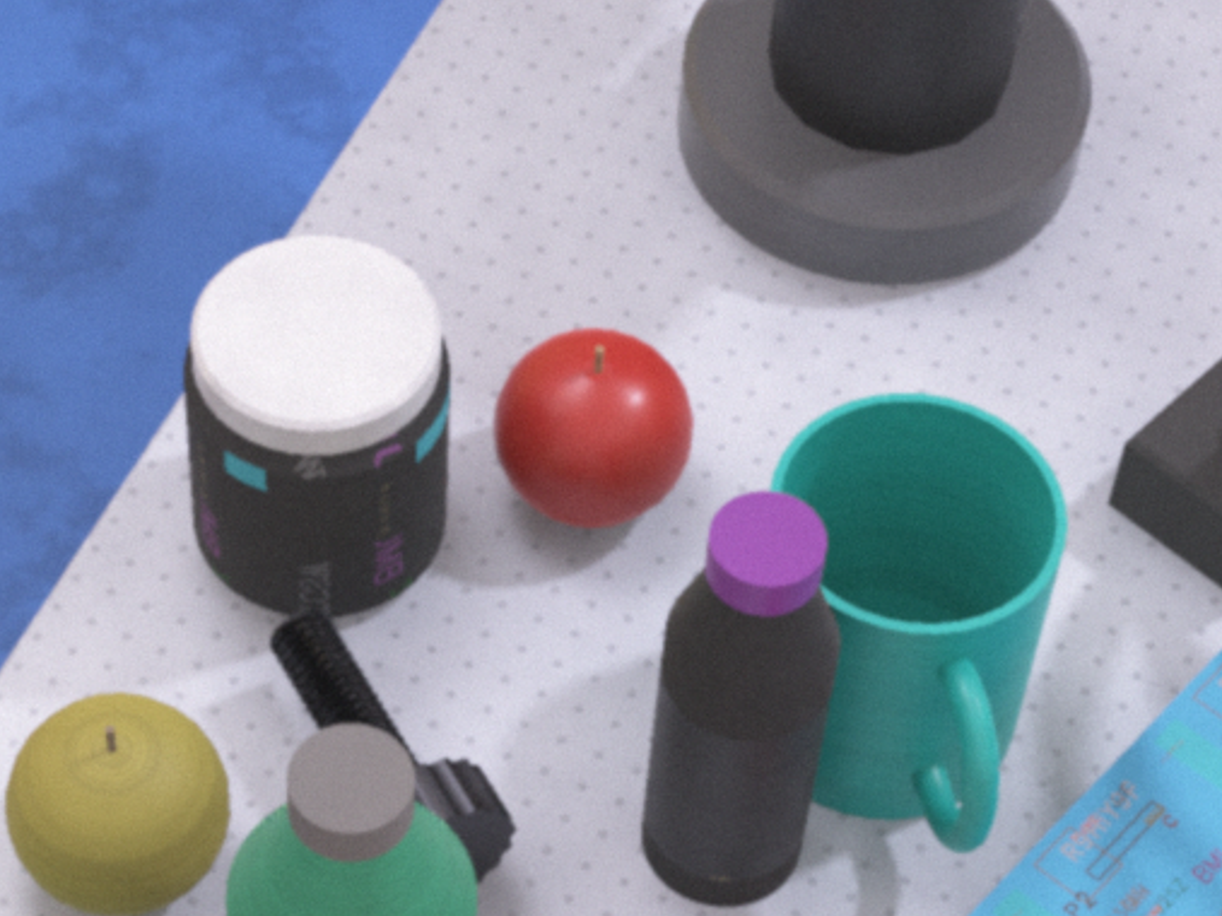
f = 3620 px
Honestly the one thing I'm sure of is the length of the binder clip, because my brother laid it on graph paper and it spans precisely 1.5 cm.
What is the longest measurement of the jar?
11 cm
